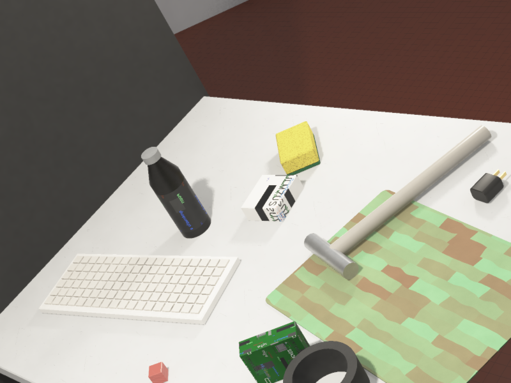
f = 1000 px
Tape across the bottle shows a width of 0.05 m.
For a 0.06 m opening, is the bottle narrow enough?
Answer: yes
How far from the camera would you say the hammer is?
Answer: 1.36 m
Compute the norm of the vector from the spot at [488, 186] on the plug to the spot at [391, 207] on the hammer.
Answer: 0.13 m
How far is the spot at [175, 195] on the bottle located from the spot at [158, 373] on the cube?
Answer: 0.3 m
